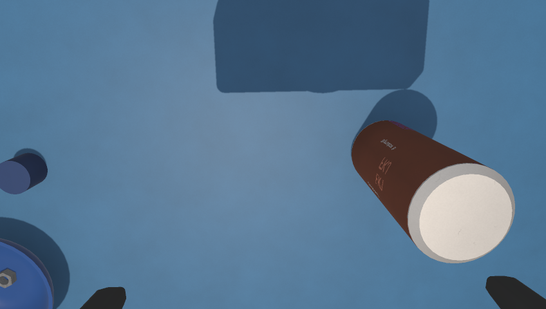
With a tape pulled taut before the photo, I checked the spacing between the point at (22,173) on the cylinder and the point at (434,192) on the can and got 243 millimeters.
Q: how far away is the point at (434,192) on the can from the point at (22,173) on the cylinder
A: 243 millimeters
